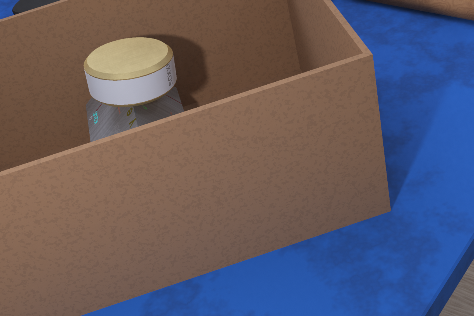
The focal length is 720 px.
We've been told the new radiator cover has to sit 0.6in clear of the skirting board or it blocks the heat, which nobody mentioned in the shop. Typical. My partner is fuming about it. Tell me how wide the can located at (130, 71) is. 3.2in.
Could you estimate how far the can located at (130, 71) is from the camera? 25.6in.
